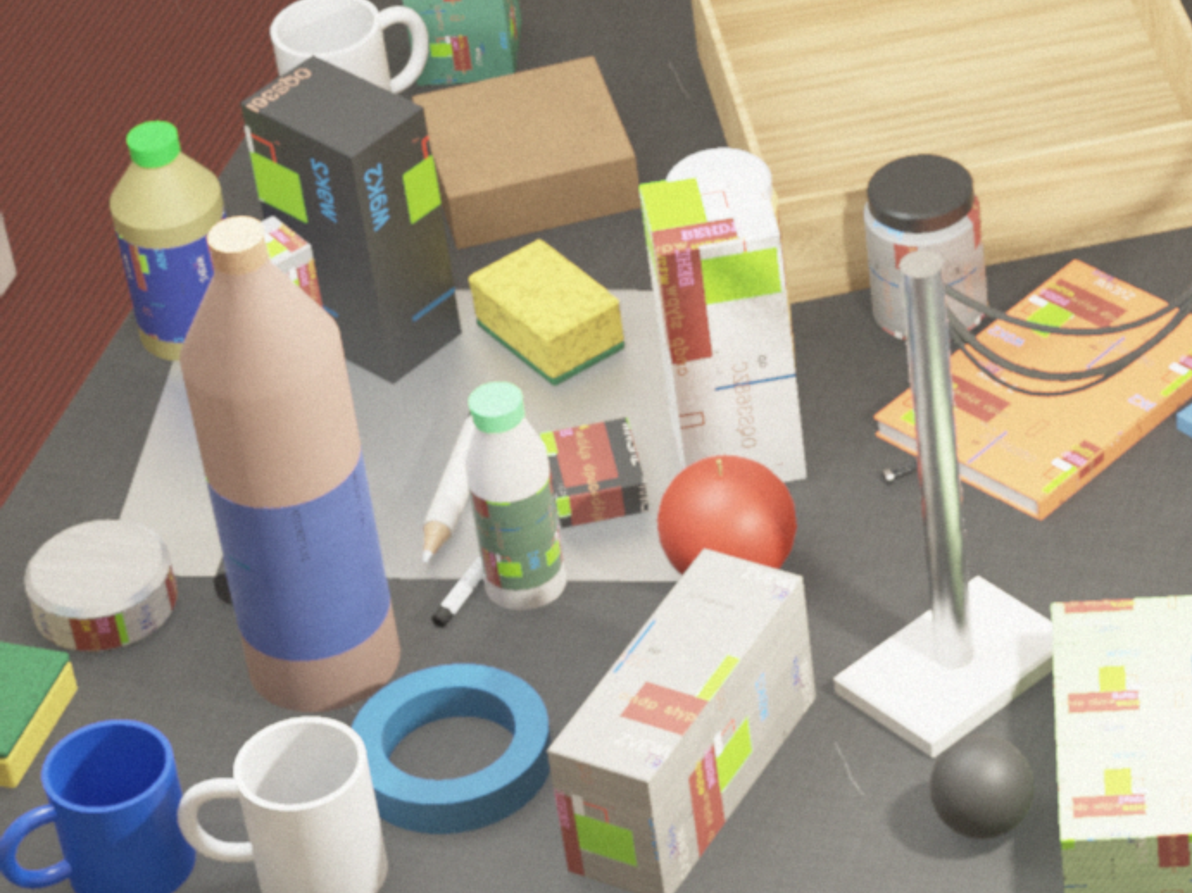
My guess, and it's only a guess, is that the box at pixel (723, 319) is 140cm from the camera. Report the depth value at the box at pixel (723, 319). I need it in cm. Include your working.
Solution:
Actual size ~ 17.3 cm
Edges: (704, 174), (742, 456)
Size in the image = sqrt((742 - 704)**2 + (456 - 174)**2) = 285 px
Focal length ~ 4550 px
Distance = focal length * actual size / size in the image = 4550 * 17.3 / 285 = 276.2 cm
